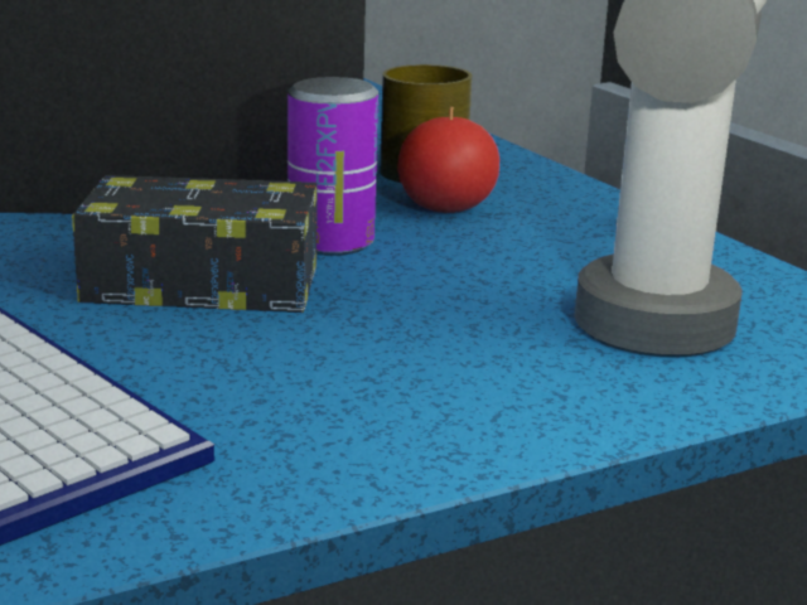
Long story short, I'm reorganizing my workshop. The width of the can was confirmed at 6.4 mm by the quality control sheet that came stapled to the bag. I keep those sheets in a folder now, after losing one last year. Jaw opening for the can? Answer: About 6.4 centimetres, going by the photo. Is 6.4 mm a typo?
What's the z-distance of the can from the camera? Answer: Looks like 93.8 centimetres.
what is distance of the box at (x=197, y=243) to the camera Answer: I'd estimate 86.2 centimetres.
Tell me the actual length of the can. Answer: I'd say 13.1 centimetres.
